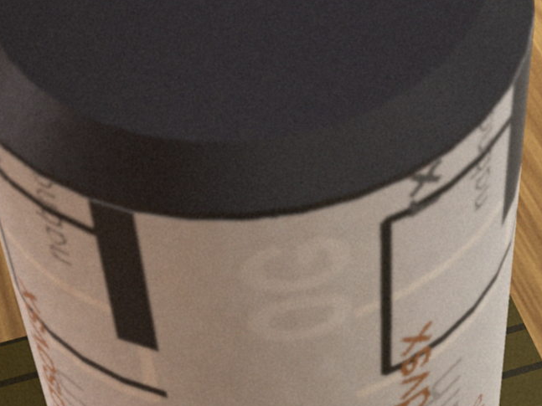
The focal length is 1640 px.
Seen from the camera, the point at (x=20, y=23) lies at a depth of 14 cm.
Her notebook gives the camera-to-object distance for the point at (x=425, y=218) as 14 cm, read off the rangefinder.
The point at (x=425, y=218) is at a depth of 14 cm.
